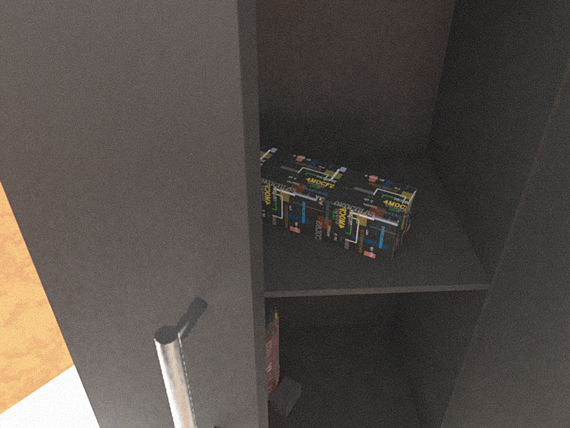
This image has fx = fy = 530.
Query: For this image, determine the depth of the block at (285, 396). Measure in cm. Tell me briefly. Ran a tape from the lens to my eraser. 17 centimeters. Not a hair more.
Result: Close to 53.9 centimeters.
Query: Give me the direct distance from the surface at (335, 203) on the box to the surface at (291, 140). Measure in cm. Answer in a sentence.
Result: It's about 12.6 centimeters.
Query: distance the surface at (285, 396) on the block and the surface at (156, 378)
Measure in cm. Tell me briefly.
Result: Around 23.6 centimeters, point to point.
